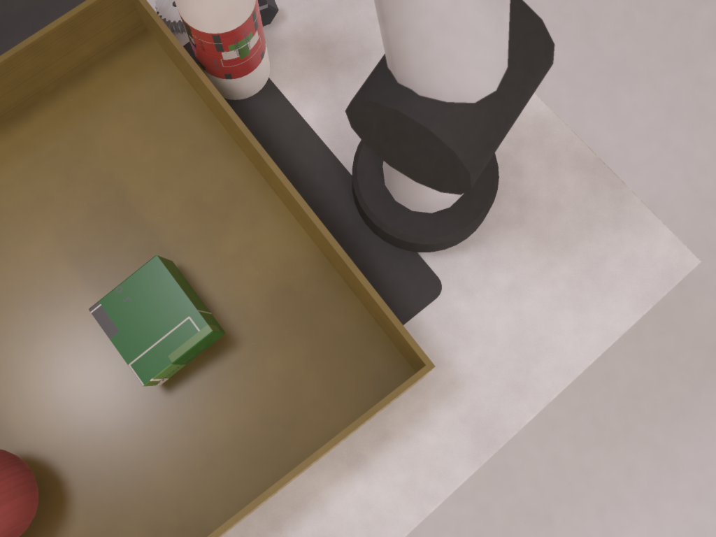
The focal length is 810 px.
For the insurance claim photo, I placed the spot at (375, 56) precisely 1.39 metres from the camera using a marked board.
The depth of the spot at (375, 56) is 1.39 metres.
